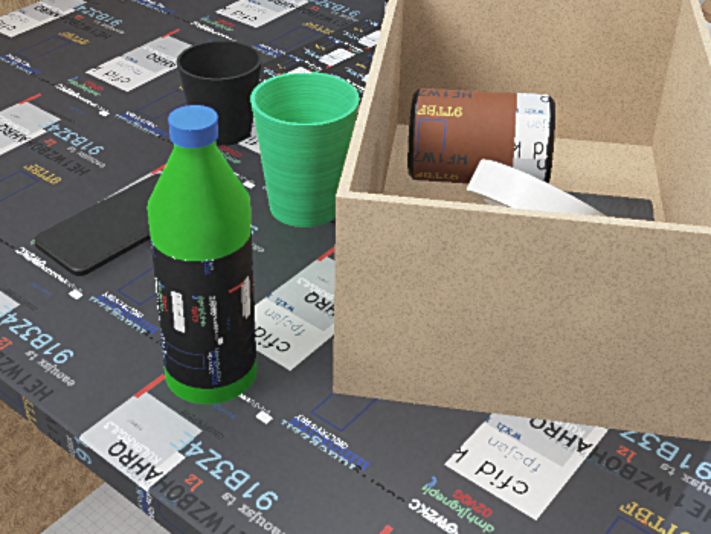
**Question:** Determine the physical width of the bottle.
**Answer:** 0.063 m.

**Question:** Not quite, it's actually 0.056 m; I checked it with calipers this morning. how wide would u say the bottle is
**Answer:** 0.056 m.

